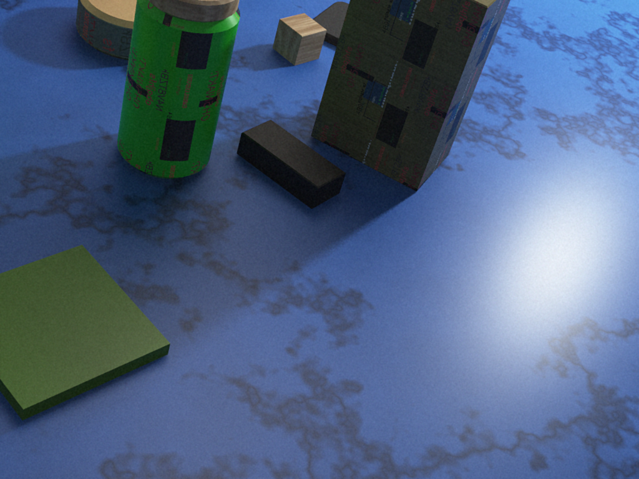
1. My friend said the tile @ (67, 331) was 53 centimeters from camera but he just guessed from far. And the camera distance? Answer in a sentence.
The camera is separated from the tile @ (67, 331) by 57.4 centimeters.
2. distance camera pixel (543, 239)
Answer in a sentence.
The camera is separated from pixel (543, 239) by 76.3 centimeters.
